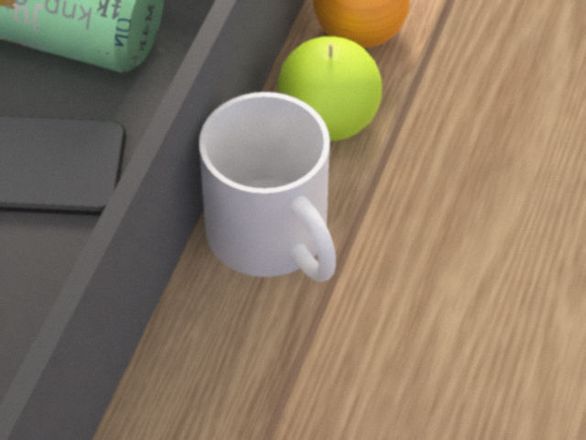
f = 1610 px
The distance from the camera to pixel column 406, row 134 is 2125 millimeters.
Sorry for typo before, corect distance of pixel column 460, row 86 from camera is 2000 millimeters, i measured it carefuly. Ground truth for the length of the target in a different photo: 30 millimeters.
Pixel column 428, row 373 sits 1751 millimeters from the camera.
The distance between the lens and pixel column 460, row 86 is 2000 millimeters.
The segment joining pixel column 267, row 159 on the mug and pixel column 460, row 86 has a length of 1125 millimeters.
